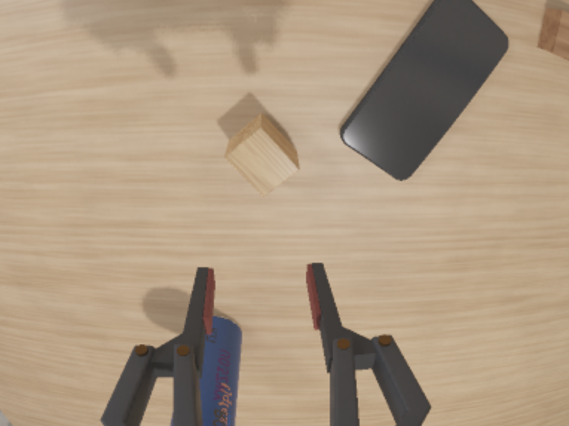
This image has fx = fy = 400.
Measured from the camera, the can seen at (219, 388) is 30.2 cm away.
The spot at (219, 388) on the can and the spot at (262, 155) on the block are 19.2 cm apart.
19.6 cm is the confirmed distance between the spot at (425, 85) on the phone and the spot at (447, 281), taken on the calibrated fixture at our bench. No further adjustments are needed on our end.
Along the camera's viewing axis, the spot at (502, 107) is 27.5 cm out.
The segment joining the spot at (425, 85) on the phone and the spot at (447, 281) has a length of 19.6 cm.
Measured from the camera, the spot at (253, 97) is 26.8 cm away.
